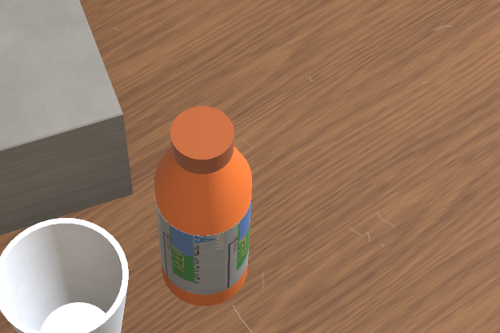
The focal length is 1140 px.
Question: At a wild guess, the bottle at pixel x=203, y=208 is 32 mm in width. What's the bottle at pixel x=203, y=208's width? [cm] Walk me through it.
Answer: Distance from the camera: about 57.0 cm
Edges: (156, 206), (250, 206)
Span in the image = 250 - 156 = 94 px
Physical span = distance from the camera * span in the image / focal length = 57.0 * 94 / 1140 = 4.7 cm
